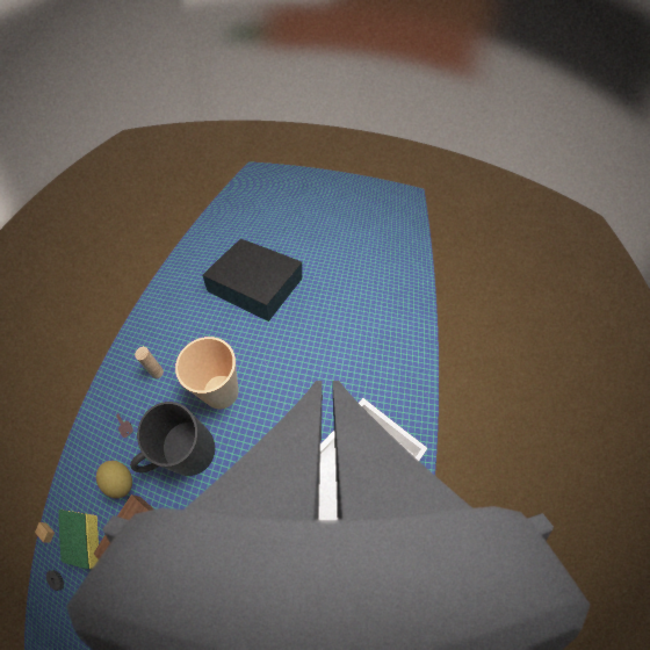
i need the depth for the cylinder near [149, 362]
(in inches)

16.1 inches

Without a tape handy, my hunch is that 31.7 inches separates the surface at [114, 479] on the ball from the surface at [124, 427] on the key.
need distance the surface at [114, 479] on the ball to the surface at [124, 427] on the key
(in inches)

4.2 inches

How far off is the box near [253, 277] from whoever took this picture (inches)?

20.6 inches

